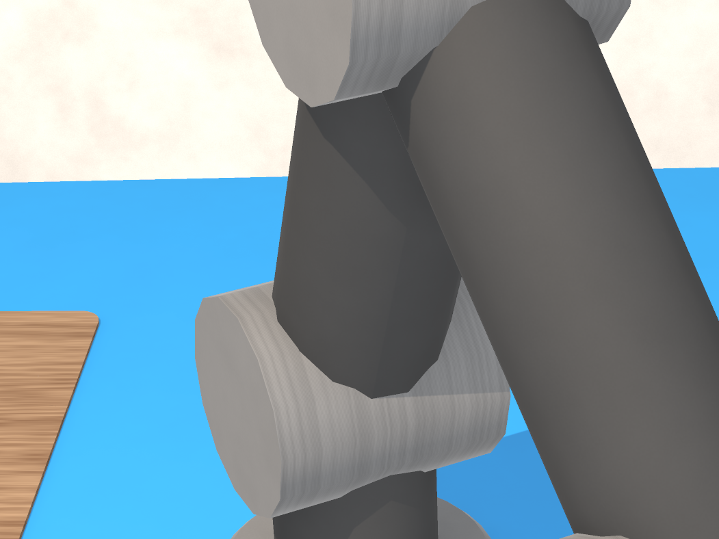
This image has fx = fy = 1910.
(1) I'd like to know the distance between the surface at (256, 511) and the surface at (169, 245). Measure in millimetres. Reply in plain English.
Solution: The distance is about 495 millimetres.
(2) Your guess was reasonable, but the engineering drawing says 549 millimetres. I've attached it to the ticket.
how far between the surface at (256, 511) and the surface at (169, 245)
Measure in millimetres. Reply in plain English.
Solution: The stated value is 549 millimetres.
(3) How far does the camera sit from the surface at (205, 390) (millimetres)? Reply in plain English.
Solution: That's 1047 millimetres.
